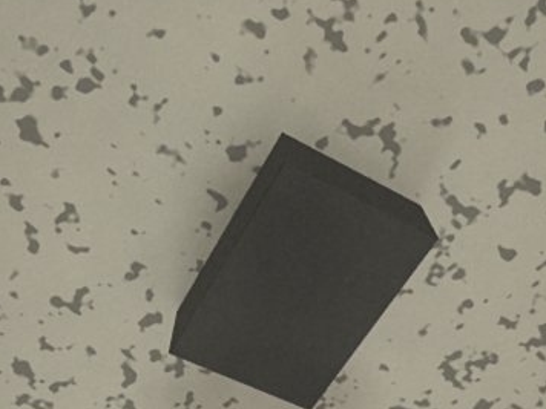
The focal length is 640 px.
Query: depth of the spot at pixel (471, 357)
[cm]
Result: 30
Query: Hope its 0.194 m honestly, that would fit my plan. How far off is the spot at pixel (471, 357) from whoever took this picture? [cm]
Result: 30
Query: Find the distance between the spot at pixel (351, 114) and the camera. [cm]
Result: 24.8
